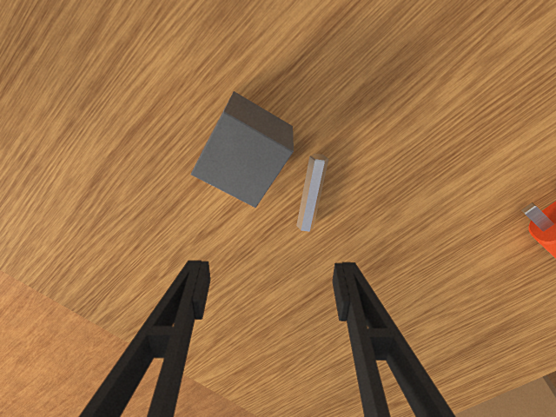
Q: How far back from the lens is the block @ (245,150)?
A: 0.154 m
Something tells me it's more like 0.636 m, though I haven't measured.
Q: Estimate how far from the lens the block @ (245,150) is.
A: 0.154 m
